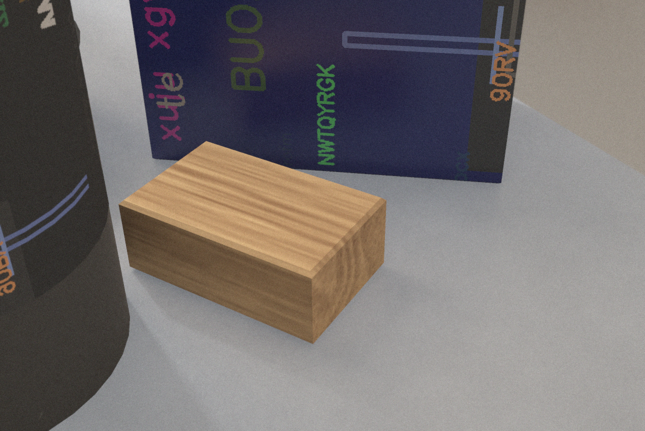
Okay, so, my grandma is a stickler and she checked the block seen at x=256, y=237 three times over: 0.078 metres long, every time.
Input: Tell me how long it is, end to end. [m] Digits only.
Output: 0.078
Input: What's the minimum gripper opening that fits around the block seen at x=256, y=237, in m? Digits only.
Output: 0.051
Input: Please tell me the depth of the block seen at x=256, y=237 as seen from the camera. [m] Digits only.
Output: 0.248
